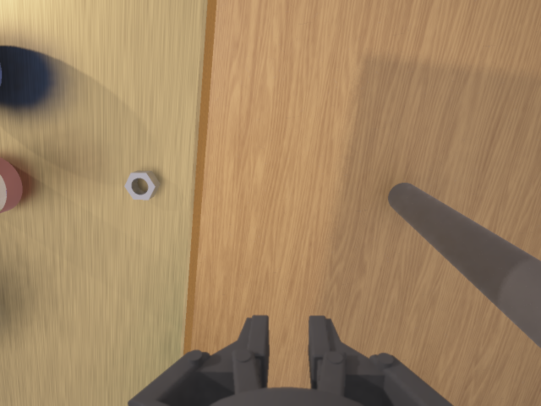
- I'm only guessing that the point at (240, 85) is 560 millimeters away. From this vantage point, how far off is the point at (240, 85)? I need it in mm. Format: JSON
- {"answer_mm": 982}
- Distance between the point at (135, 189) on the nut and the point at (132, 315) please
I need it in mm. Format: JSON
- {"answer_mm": 108}
